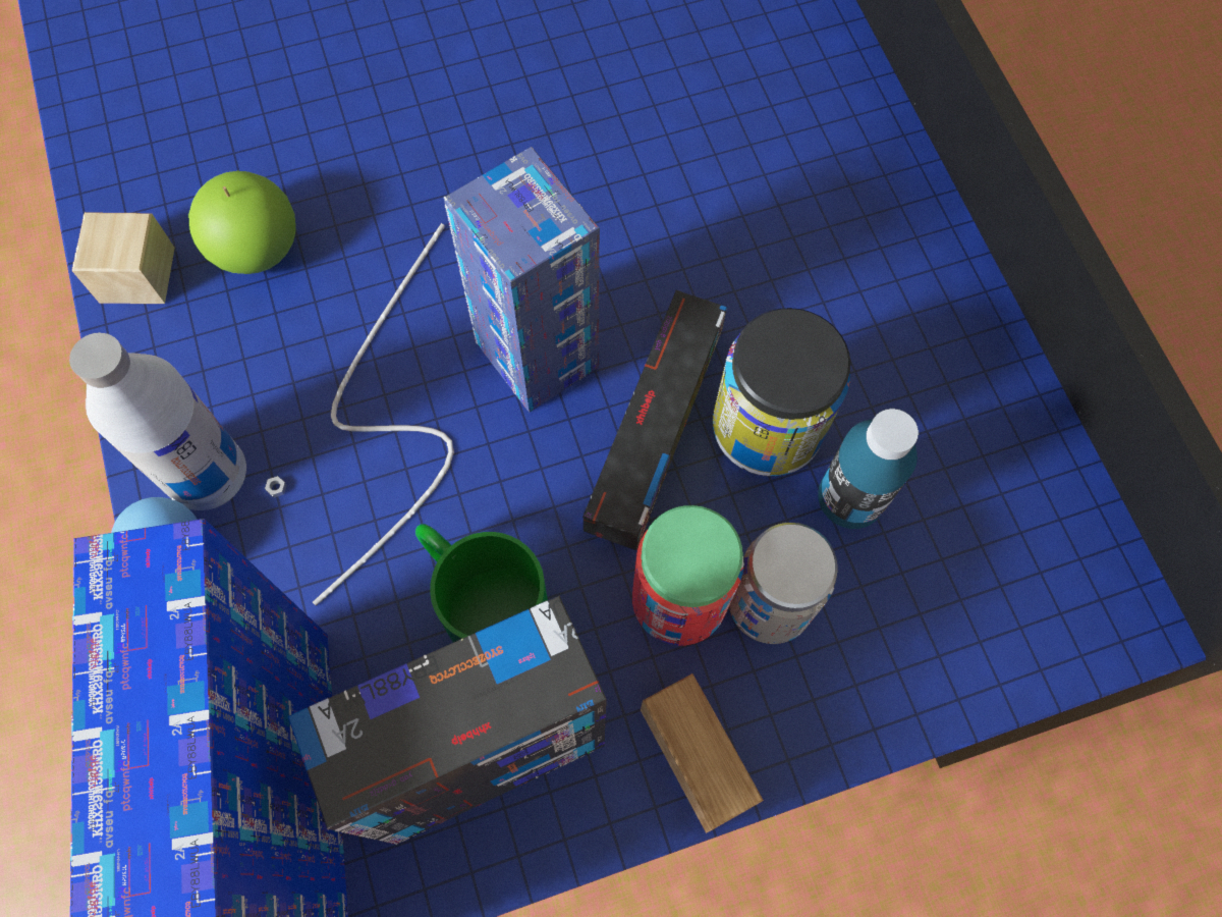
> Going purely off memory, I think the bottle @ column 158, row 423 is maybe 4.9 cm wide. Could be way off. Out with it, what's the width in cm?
about 6.1 cm
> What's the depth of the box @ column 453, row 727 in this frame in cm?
about 56.3 cm
